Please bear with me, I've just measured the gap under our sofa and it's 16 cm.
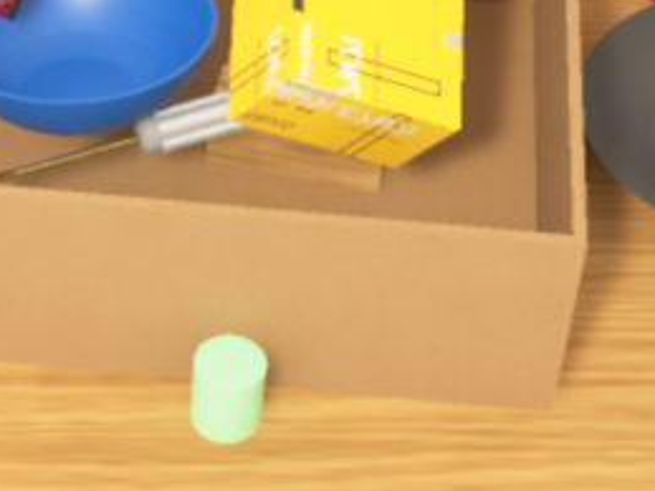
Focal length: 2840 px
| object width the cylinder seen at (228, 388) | 3 cm |
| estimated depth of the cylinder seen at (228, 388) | 135 cm |
